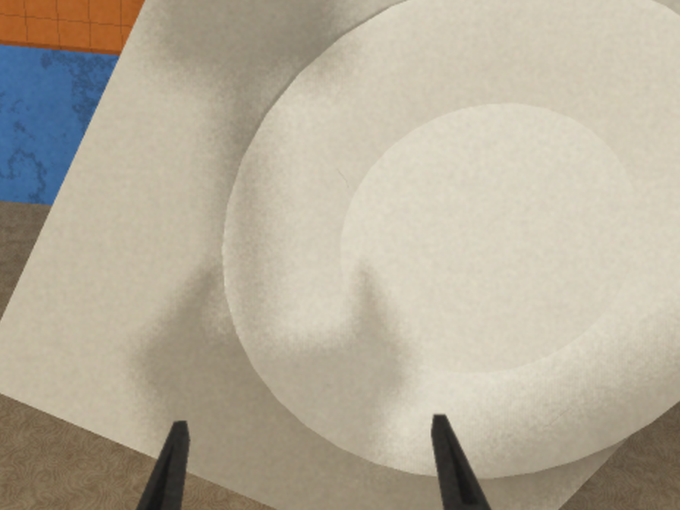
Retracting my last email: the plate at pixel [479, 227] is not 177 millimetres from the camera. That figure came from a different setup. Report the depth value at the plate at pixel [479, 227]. 261 millimetres
